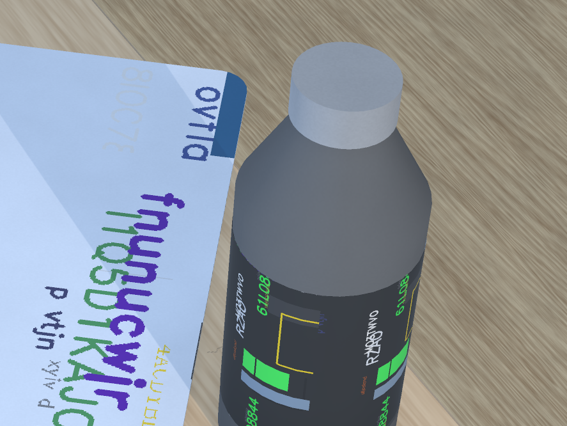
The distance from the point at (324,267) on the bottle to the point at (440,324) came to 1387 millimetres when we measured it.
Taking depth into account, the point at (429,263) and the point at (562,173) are 205 millimetres apart.
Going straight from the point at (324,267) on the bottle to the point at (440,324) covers 1387 millimetres.
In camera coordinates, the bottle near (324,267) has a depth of 562 millimetres.
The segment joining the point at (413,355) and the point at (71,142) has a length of 1201 millimetres.
